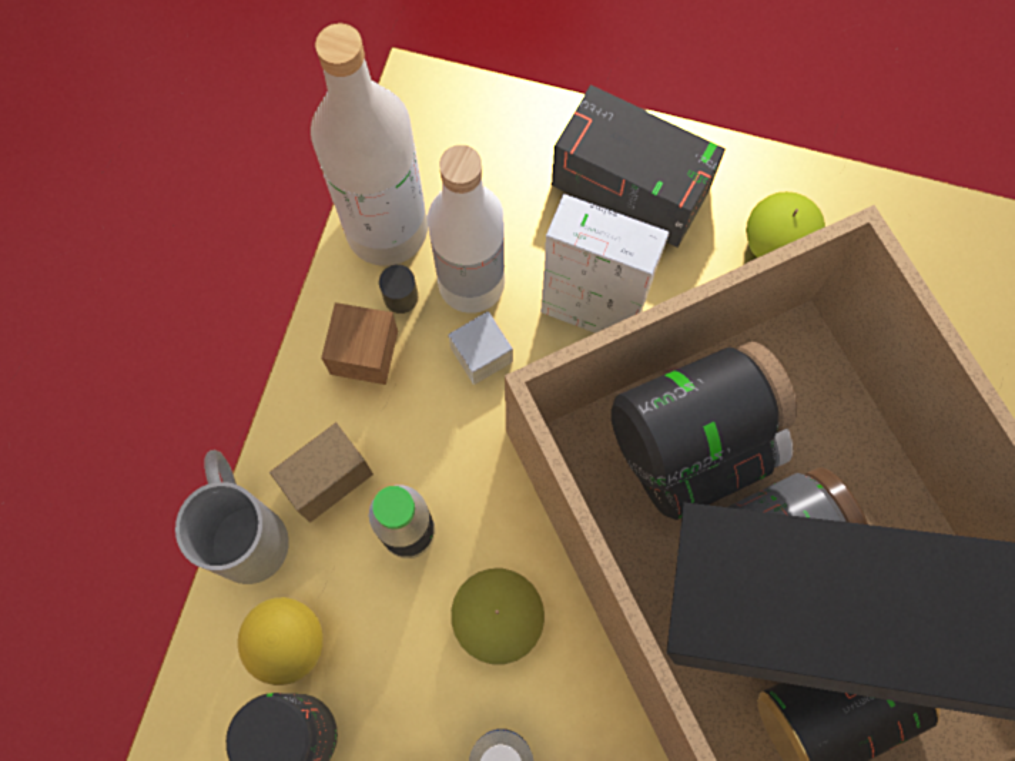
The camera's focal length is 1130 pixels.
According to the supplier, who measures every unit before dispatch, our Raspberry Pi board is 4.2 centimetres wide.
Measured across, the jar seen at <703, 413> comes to 7.3 centimetres.
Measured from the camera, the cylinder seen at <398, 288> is 96.4 centimetres away.
